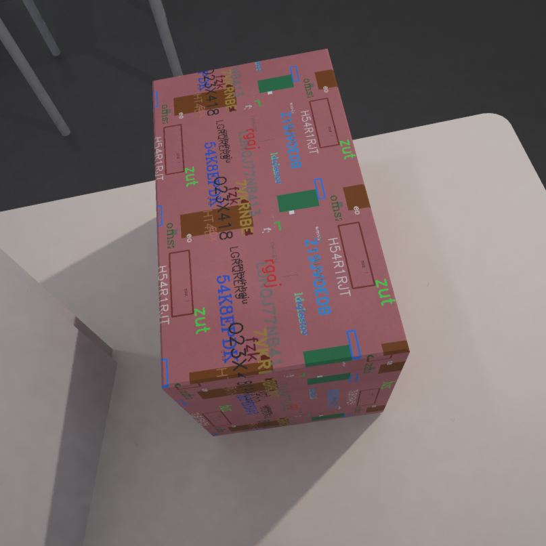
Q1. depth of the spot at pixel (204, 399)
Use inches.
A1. 6.3

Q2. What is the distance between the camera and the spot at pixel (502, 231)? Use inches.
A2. 9.6

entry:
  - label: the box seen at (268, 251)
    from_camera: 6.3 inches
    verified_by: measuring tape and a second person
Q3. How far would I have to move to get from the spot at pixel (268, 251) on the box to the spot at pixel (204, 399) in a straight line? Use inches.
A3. 2

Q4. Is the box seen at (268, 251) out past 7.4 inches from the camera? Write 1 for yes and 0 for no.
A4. 0

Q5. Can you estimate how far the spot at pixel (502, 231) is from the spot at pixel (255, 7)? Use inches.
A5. 68

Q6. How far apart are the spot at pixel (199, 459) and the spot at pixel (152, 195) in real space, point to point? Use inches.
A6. 5.4

